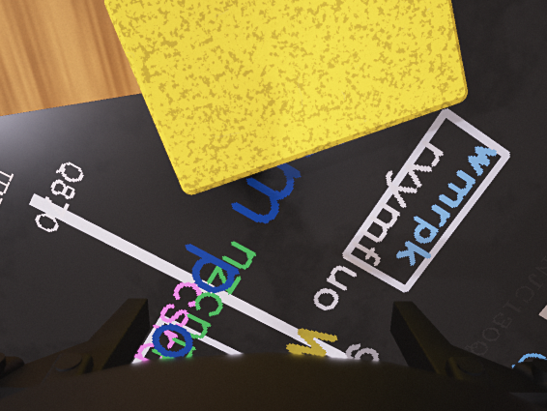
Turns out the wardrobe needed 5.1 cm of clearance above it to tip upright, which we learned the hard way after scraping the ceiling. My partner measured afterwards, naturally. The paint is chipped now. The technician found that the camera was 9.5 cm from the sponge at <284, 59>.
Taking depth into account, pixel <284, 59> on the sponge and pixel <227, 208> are 6.4 cm apart.
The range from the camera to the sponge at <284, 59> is 9.5 cm.
